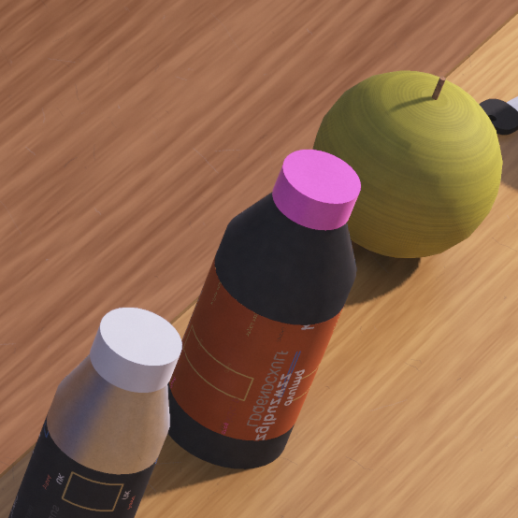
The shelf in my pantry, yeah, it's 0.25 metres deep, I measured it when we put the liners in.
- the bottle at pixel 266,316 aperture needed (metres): 0.05
